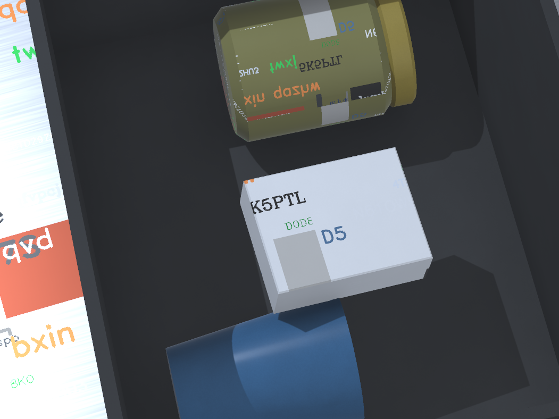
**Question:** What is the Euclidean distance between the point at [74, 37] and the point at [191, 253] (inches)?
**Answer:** 6.2 in

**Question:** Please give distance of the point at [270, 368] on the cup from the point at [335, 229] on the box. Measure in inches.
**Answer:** 3.3 in

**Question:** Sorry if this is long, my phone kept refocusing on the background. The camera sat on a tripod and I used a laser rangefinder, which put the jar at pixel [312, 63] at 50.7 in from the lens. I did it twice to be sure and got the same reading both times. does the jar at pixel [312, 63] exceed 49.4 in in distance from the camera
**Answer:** Yep

